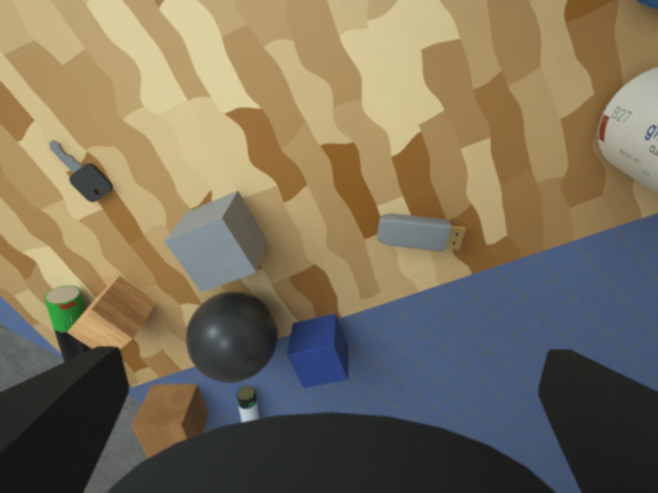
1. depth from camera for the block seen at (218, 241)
8.8 inches
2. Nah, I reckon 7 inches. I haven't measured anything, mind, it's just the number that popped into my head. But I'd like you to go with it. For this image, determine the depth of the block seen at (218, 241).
8.8 inches
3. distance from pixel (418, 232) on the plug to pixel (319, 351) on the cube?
3.8 inches
